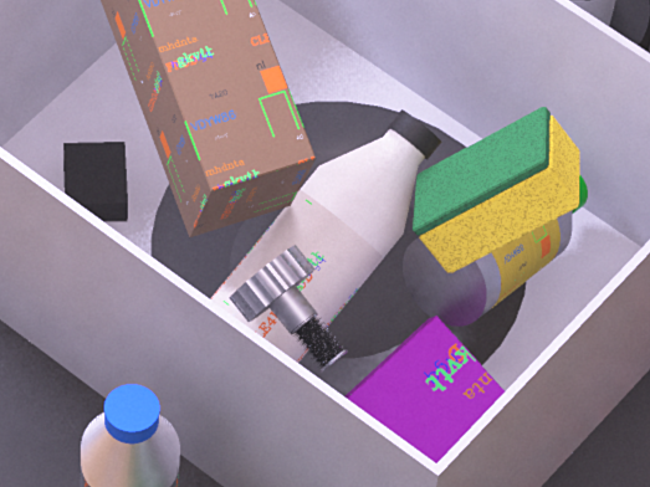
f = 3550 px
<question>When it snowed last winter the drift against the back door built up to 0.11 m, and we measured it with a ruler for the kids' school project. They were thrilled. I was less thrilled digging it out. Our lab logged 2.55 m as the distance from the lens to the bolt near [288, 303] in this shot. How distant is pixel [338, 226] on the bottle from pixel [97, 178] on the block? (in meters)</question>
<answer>0.25</answer>
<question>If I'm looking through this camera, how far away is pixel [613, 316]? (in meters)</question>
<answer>2.55</answer>
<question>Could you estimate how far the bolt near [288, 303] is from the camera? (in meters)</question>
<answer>2.55</answer>
